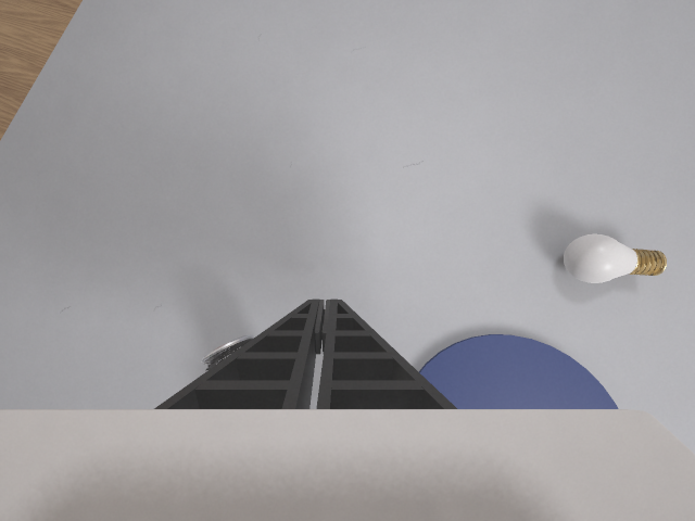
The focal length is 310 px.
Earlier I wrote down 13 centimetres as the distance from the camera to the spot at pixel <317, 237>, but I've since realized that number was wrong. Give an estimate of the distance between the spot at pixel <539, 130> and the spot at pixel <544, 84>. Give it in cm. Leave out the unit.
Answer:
3
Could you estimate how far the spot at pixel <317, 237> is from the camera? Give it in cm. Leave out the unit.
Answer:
17
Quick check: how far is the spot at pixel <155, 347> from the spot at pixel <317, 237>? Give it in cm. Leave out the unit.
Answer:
11
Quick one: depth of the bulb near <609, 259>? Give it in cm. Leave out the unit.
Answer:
13
